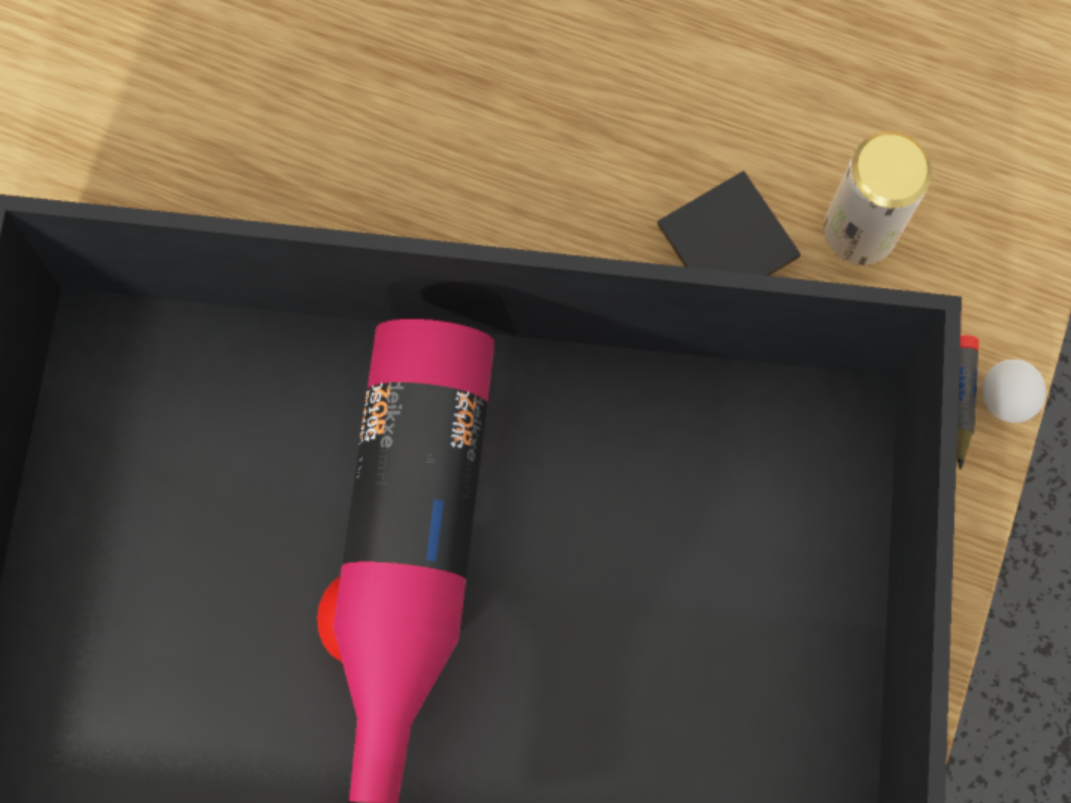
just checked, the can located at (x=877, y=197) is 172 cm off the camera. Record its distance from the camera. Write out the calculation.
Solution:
Distance from the camera = 172.0 cm (your figure)
There's nothing to calculate: the depth is 172.0 cm.
